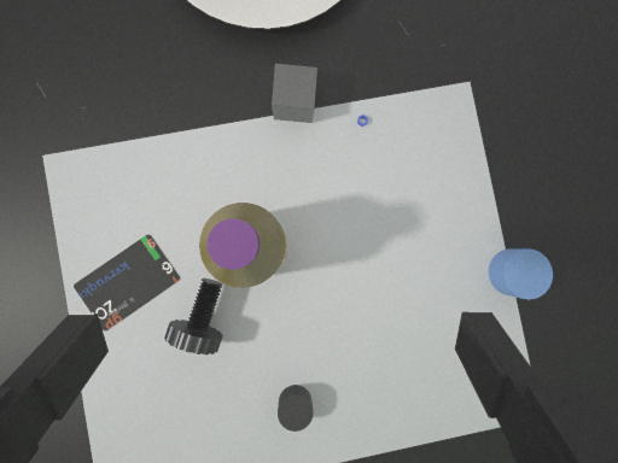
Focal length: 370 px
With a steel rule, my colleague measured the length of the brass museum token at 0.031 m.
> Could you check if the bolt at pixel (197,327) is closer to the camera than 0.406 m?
yes
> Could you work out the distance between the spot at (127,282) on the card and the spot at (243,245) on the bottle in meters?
~0.192 m
